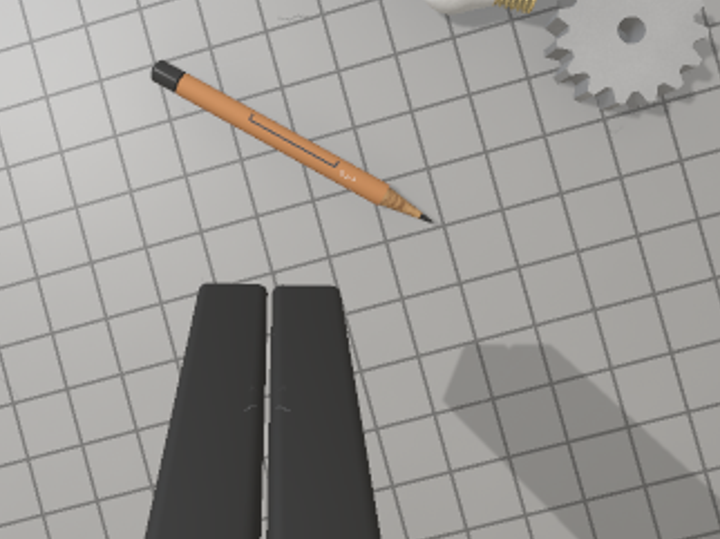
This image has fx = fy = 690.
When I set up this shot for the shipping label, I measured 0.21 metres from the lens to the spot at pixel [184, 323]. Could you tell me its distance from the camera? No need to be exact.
No need to estimate: it's 0.21 metres.
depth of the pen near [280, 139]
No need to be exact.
The depth is 0.2 metres.
